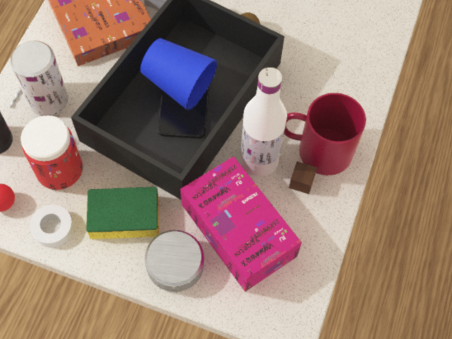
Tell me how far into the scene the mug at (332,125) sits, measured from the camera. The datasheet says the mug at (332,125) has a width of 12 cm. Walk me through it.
Physical size: about 12.0 cm (from the question)
Endpoints: (299, 152), (363, 110)
Size in pixels = sqrt((363 - 299)^2 + (152 - 110)^2) = 77 px
Focal length: about 700 px
Distance = focal length * physical size / size in pixels = 700 * 12.0 / 77 = 109.1 cm
